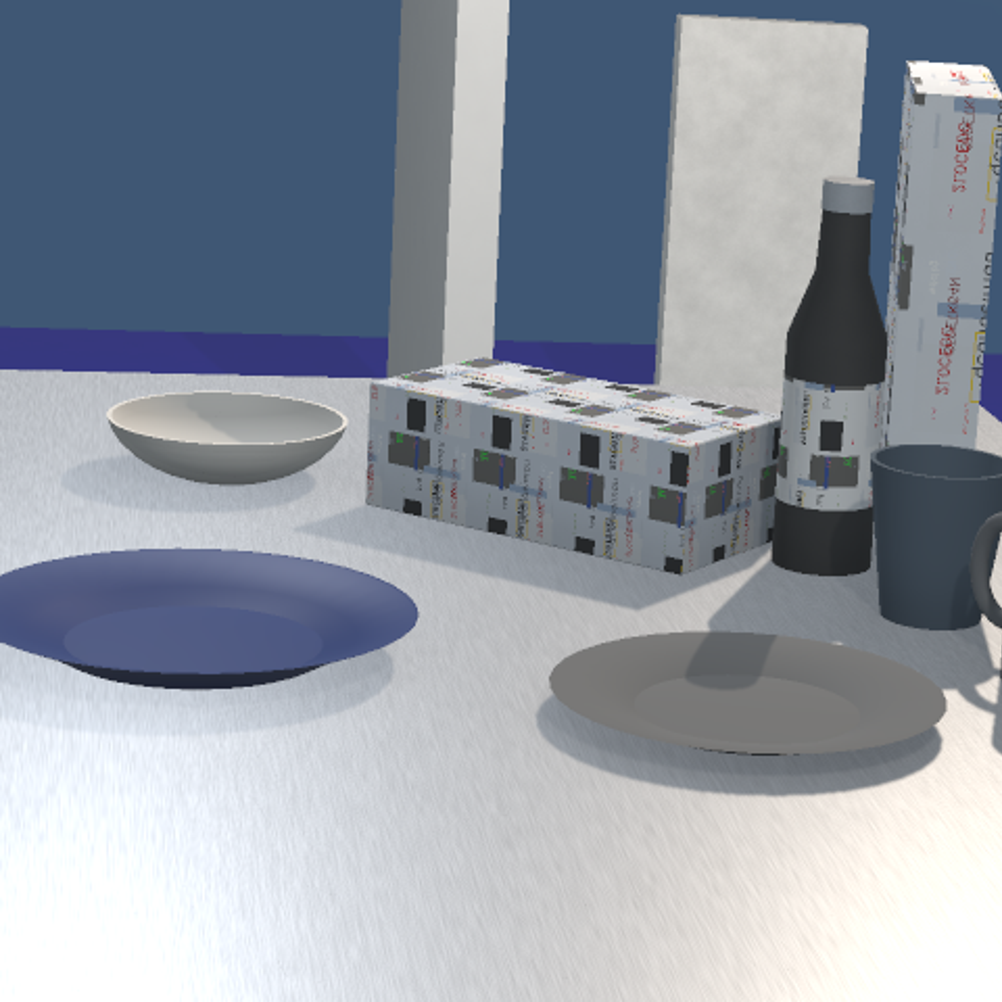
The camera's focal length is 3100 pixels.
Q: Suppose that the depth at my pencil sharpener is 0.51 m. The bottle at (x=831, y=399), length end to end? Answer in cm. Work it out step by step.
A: Depth ~ 180.9 cm
Edges: (820, 575), (848, 177)
Size in pixels = sqrt((848 - 820)**2 + (575 - 177)**2) = 399 px
True size = depth * size in pixels / focal length = 180.9 * 399 / 3100 = 23.3 cm
